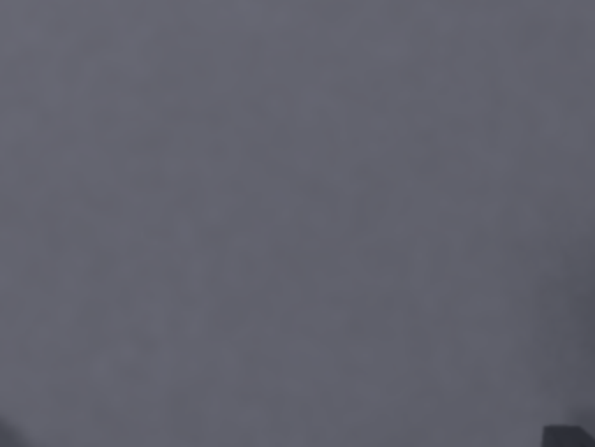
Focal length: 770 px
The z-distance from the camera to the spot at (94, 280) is 0.127 m.
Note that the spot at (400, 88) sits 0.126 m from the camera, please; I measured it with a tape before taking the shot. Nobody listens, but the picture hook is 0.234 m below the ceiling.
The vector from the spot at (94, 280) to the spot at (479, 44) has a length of 0.078 m.
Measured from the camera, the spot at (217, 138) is 0.128 m away.
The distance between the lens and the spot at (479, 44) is 0.124 m.
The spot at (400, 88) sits 0.126 m from the camera.
